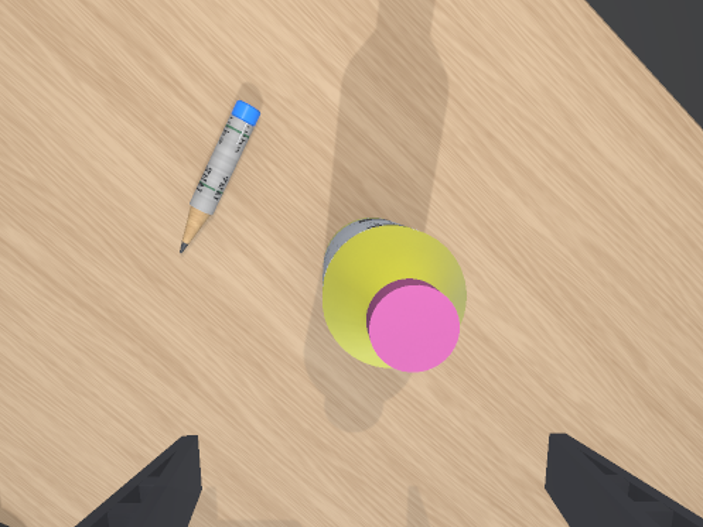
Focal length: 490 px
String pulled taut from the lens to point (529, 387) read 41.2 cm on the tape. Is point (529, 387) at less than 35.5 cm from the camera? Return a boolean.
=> False
